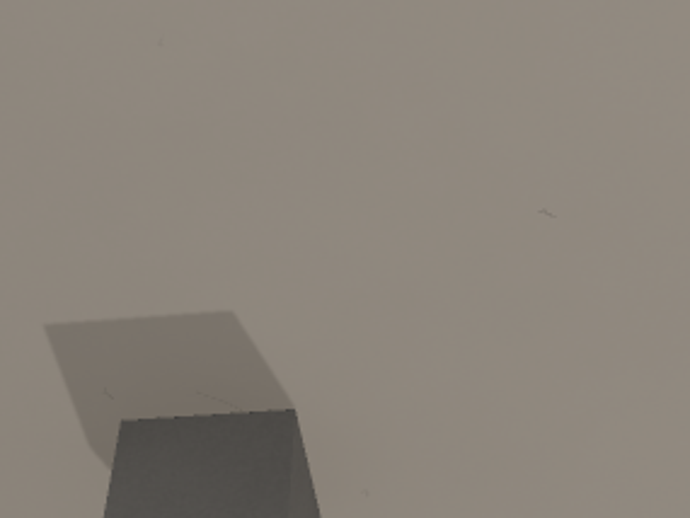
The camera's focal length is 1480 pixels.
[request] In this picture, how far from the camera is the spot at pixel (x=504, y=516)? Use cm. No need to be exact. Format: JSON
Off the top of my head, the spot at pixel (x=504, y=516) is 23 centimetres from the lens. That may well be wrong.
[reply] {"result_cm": 24}
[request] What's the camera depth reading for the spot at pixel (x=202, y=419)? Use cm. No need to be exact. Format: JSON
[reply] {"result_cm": 22}
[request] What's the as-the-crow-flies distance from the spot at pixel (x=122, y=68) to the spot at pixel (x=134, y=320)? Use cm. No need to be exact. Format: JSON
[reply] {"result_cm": 4}
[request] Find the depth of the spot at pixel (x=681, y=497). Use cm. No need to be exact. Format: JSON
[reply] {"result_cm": 23}
